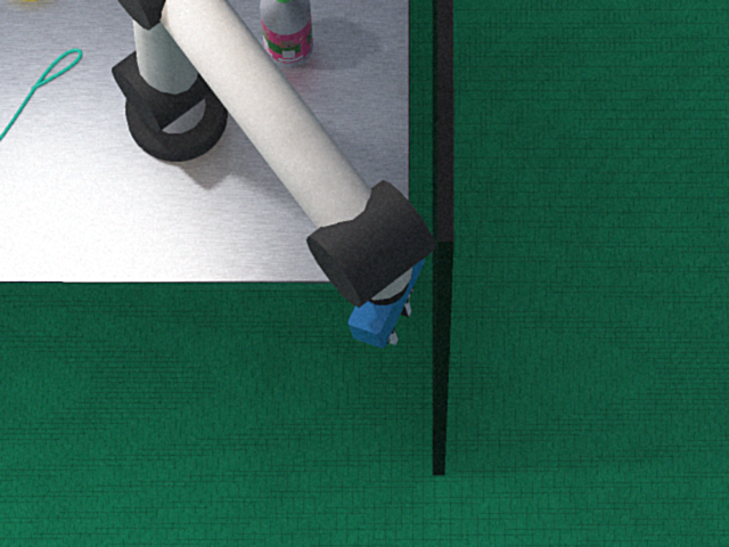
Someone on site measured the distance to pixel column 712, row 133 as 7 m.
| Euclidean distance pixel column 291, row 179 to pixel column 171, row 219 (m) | 0.7 |
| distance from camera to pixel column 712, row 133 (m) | 7 |
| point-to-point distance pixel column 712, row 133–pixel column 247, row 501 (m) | 1.4 |
